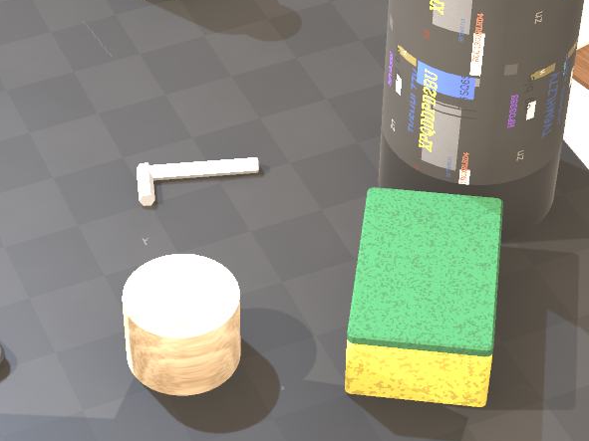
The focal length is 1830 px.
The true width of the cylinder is 5cm.
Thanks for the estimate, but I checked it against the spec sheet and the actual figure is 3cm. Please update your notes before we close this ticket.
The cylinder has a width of 3cm.
